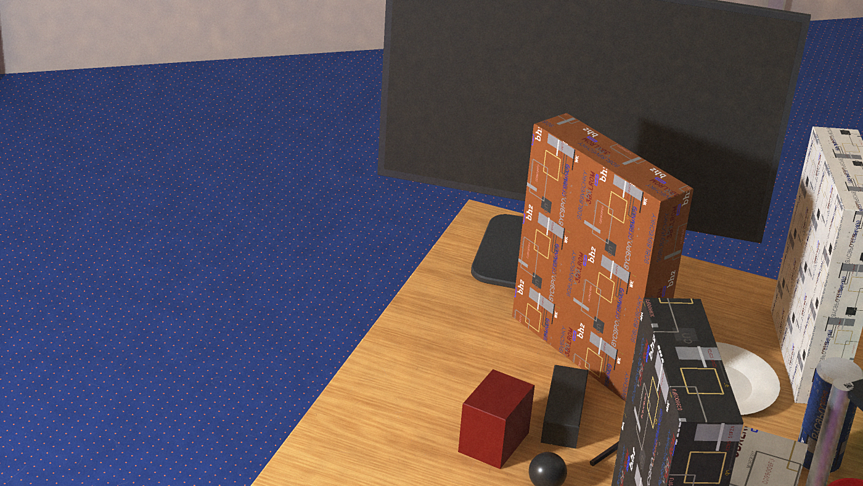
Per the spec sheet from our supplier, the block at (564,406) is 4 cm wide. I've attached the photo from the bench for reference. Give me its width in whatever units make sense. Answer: 4 cm
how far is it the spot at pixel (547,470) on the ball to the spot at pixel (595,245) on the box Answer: 27 cm
